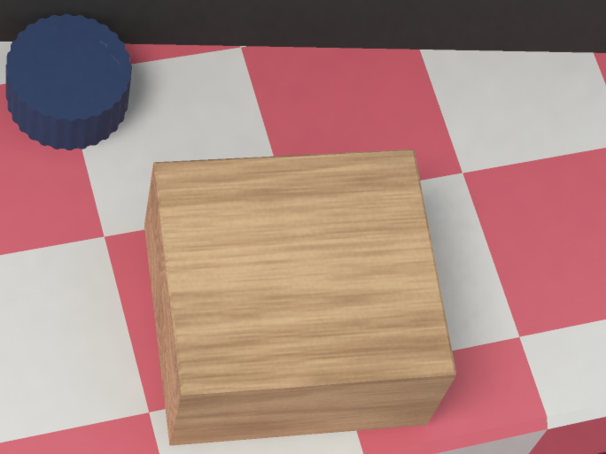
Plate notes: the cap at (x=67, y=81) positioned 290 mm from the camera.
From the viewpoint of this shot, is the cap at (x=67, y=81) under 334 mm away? Yep.
